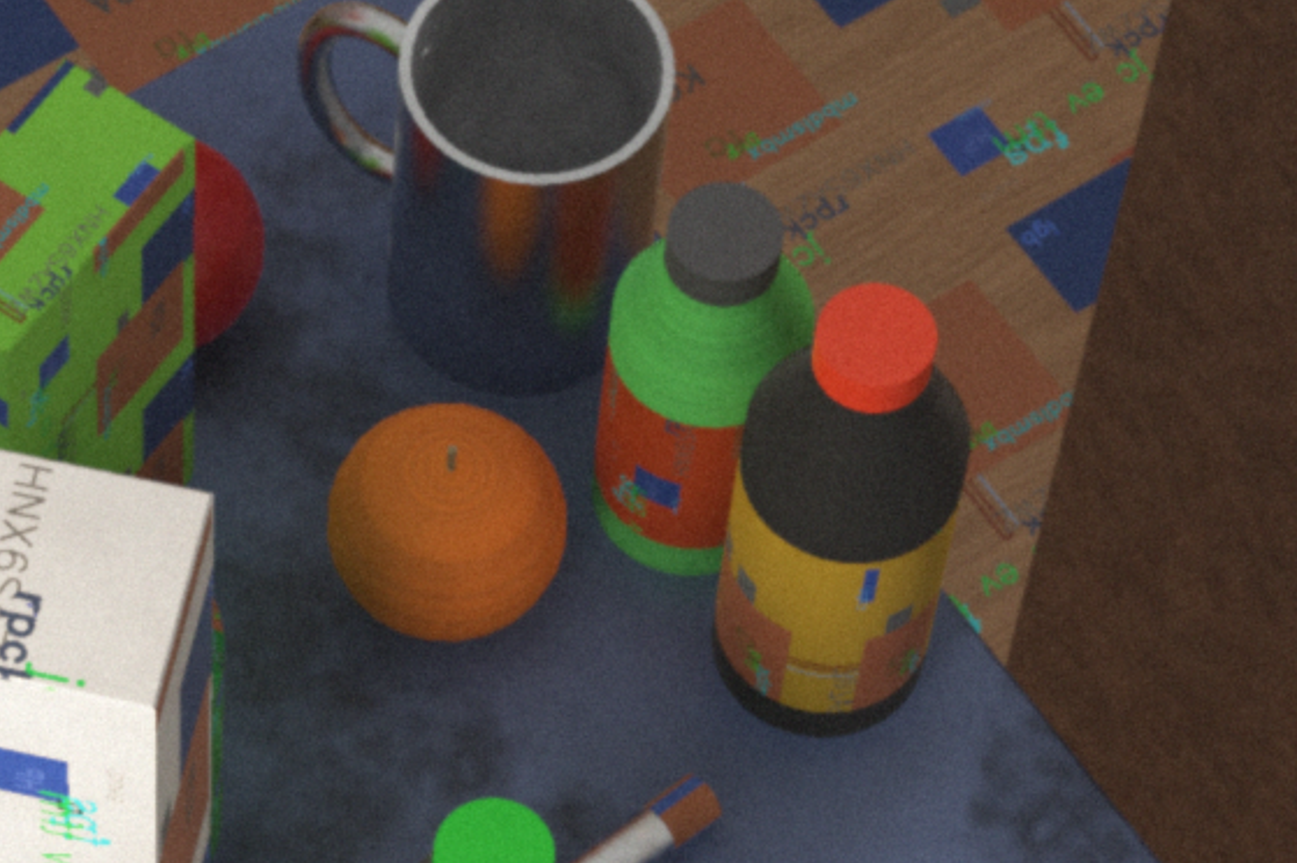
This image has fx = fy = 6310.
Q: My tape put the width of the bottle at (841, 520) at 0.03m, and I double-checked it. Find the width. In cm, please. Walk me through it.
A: Physical span = 3.0 cm (your figure)
No estimate is needed, so the answer is 3.0 cm.
